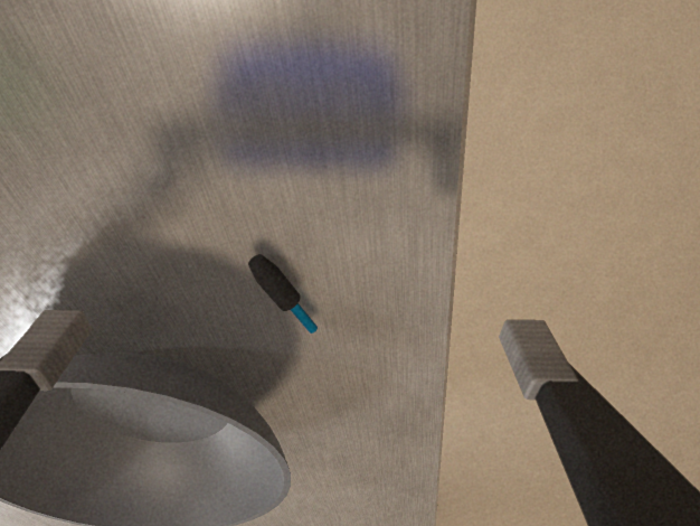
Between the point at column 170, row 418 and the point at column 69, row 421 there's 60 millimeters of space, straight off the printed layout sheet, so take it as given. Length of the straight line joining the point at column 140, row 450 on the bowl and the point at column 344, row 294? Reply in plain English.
The straight-line distance between the point at column 140, row 450 on the bowl and the point at column 344, row 294 is 196 millimeters.
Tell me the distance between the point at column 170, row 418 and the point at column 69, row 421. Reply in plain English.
Measured point to point, the point at column 170, row 418 and the point at column 69, row 421 are 60 millimeters apart.
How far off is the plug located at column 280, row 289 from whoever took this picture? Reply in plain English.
The distance from the camera to the plug located at column 280, row 289 is 176 millimeters.
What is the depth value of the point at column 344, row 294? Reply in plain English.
The depth at the point at column 344, row 294 is 195 millimeters.
